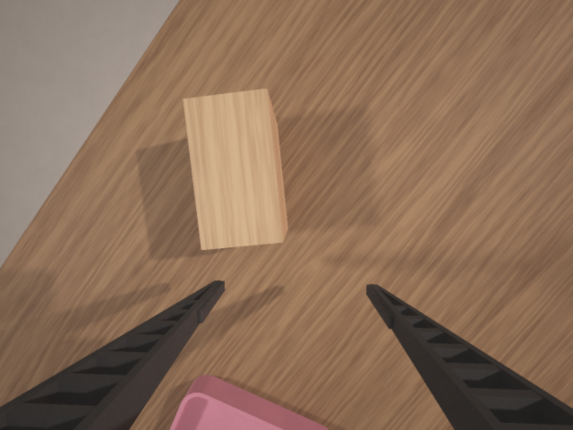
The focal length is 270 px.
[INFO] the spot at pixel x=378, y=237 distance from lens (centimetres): 19.2
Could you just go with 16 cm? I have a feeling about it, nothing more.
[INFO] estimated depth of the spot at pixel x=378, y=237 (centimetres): 19.2
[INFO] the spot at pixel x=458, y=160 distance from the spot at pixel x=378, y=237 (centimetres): 7.7
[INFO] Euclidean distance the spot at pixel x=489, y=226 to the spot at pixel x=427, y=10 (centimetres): 15.4
